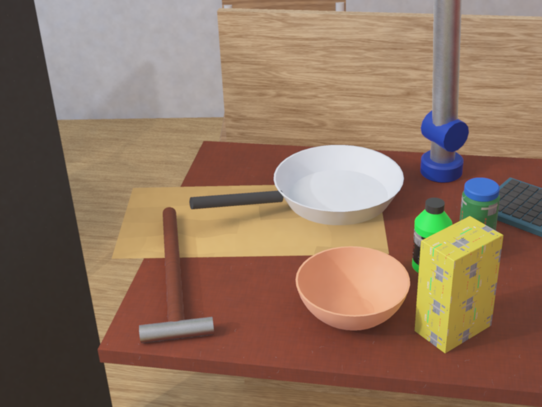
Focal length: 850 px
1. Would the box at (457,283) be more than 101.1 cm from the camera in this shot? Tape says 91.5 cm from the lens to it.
No.
